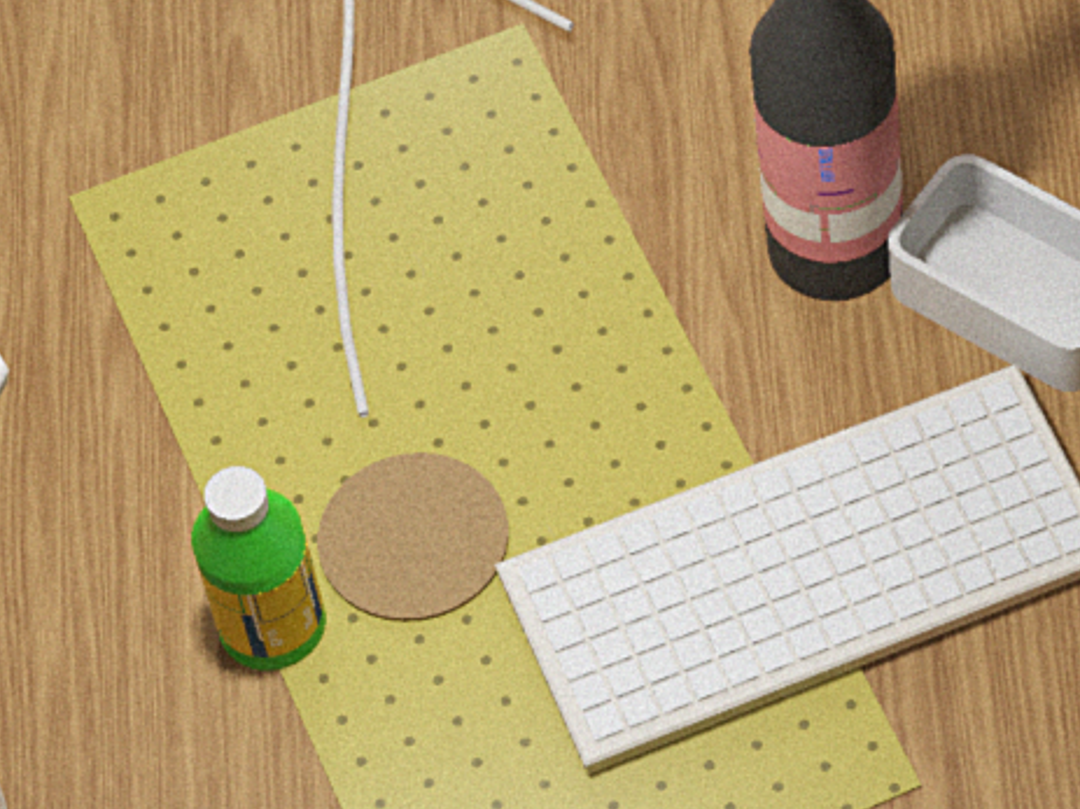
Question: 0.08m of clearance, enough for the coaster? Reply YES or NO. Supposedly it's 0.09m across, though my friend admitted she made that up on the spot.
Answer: NO

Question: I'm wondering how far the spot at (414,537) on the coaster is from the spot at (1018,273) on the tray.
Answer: 0.36m

